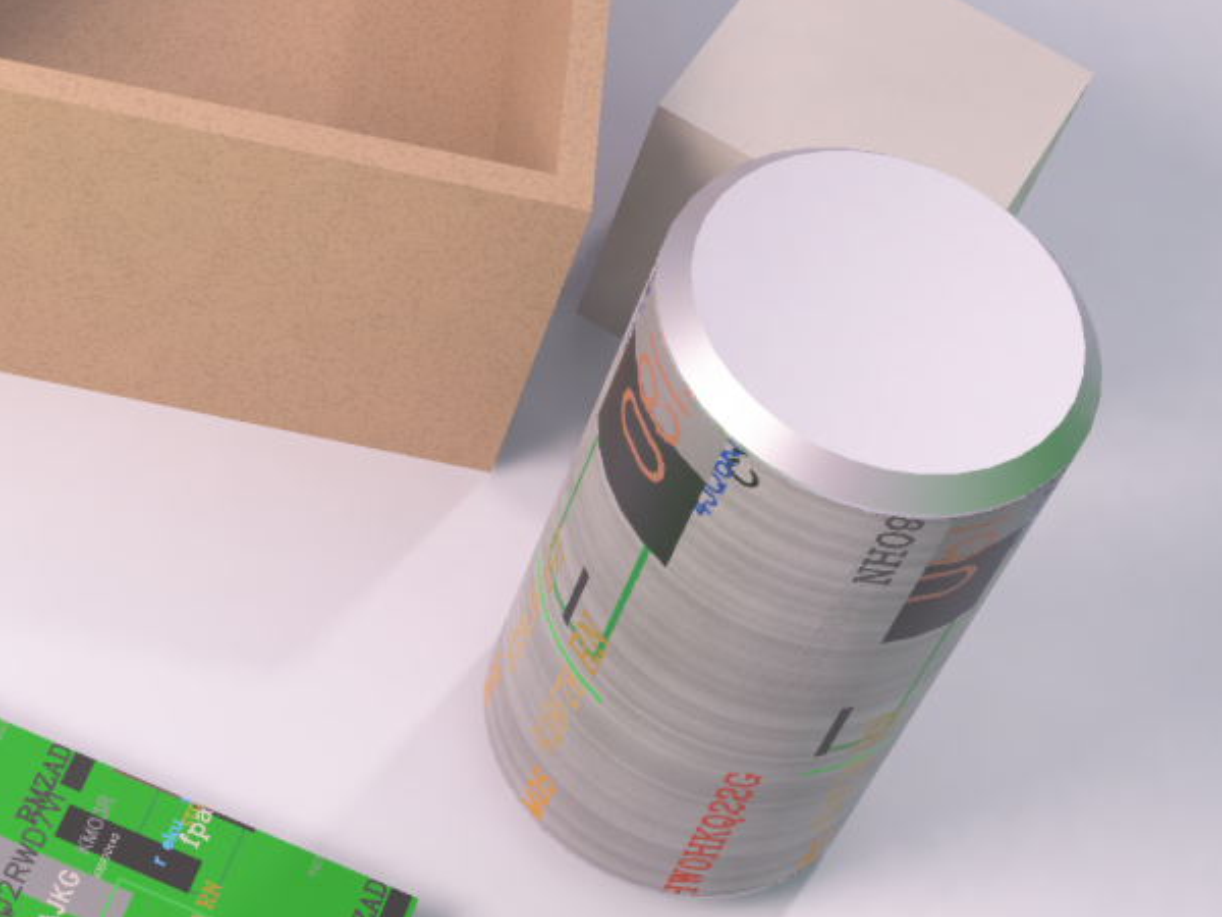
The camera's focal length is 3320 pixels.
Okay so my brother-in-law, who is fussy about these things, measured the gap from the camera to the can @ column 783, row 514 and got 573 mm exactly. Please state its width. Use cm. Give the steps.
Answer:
Distance from the camera ≈ 57.3 cm (given)
Edges: (594, 410), (960, 639)
Size in the image = √((960 − 594)² + (639 − 410)²) = 432 px
Real size = distance from the camera × size in the image ÷ focal length = 57.3 × 432 ÷ 3320 = 7.5 cm
